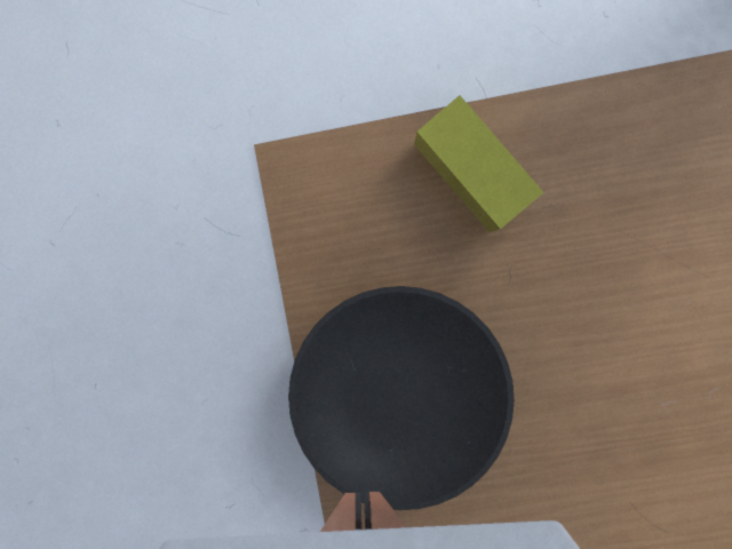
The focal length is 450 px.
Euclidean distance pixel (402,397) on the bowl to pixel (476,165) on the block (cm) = 13
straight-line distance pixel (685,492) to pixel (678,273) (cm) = 12
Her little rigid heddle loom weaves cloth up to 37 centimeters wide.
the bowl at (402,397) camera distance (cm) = 24
